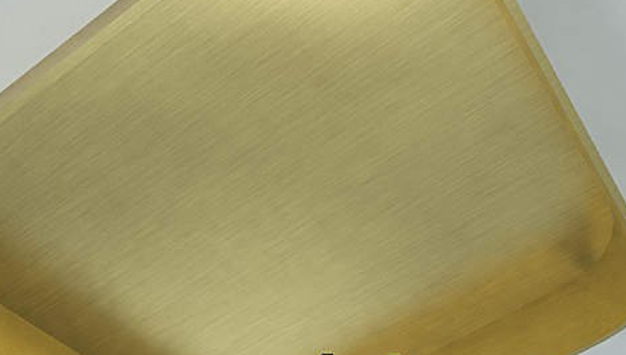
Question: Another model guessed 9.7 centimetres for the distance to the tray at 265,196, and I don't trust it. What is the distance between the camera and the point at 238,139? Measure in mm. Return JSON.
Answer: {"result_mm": 172}

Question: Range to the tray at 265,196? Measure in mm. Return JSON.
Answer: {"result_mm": 183}

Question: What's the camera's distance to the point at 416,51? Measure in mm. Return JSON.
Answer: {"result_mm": 157}

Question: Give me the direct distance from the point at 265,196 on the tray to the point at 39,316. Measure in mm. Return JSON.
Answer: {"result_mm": 87}

